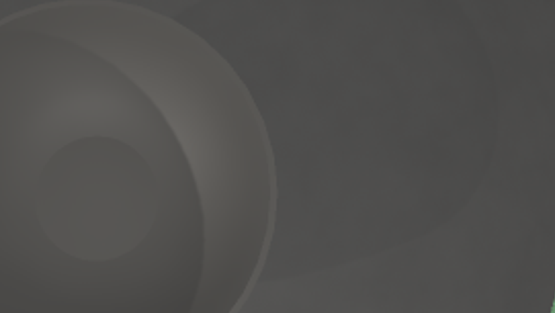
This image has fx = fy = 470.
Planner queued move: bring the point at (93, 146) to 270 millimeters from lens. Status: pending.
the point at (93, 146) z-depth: 251 millimeters
